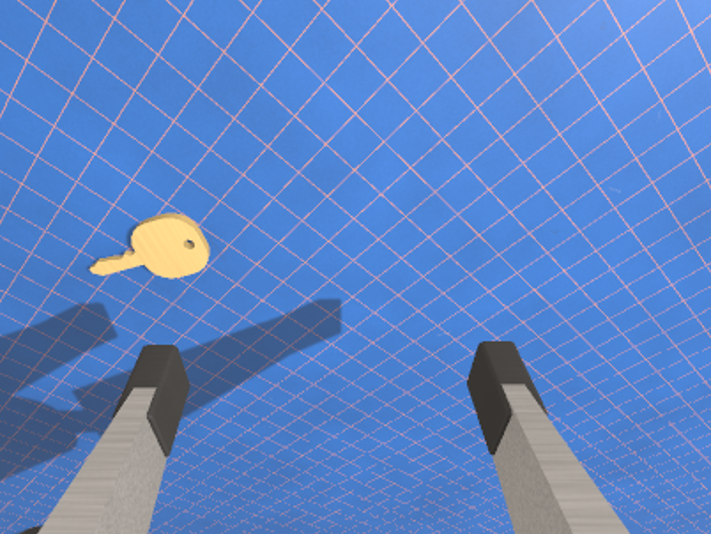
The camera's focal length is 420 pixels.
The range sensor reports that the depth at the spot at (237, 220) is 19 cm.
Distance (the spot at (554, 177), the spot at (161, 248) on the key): 18 cm
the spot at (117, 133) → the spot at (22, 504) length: 36 cm
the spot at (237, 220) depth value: 19 cm
